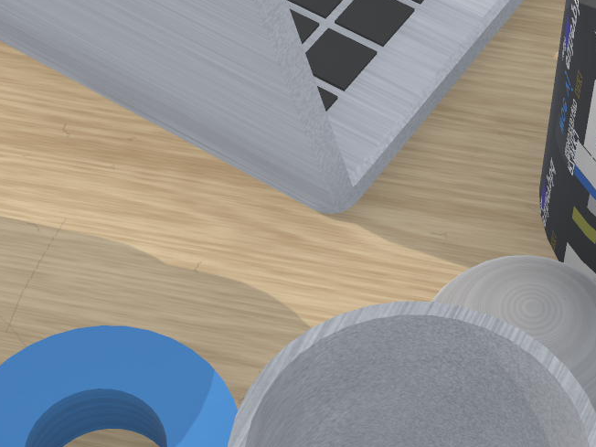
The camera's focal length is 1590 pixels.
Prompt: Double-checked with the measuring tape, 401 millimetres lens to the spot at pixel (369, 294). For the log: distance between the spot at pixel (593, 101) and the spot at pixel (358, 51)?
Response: 102 millimetres

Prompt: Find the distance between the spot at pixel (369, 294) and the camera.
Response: It's 401 millimetres away.

